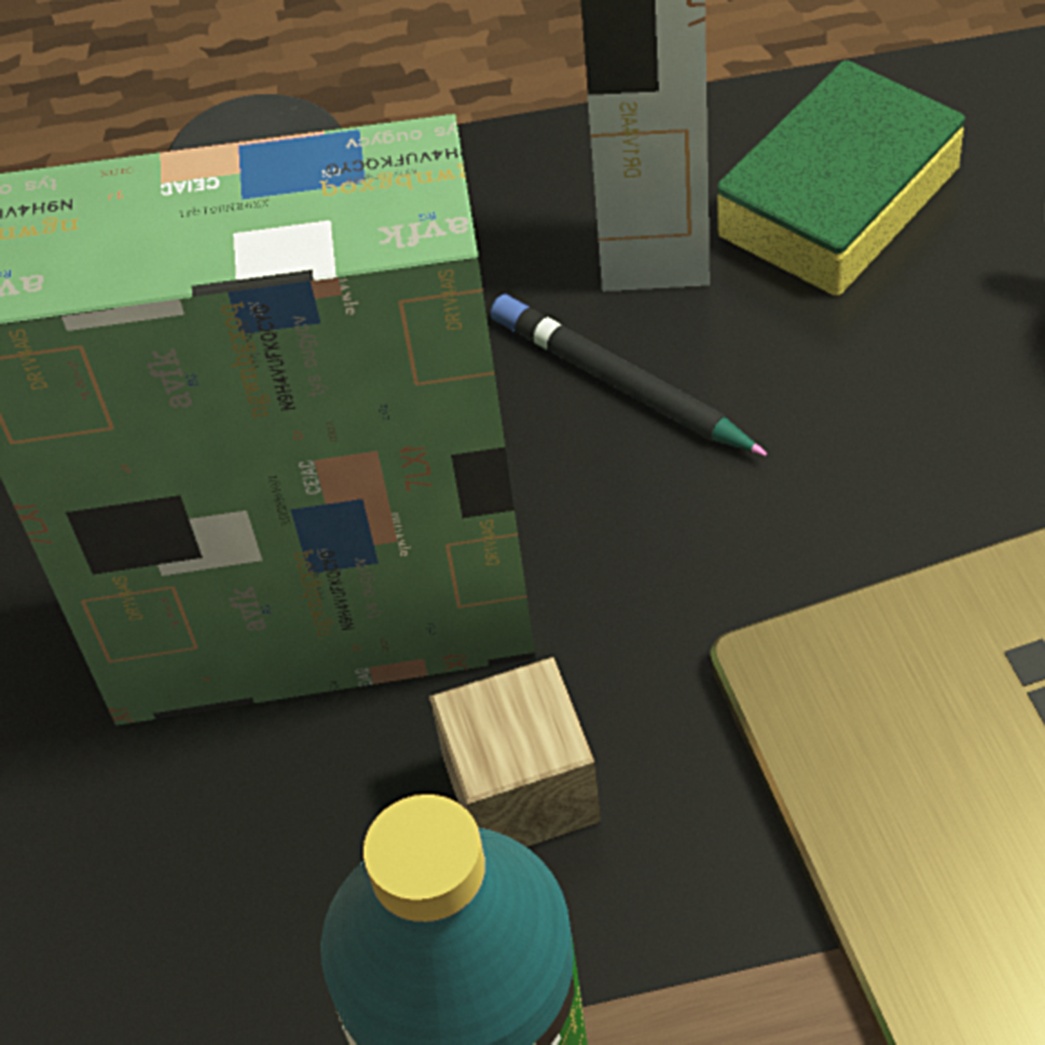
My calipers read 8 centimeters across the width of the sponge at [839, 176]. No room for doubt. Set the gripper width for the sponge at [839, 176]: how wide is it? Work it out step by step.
True size = 8.0 cm (your figure)
No estimate is needed, so the answer is 8.0 cm.
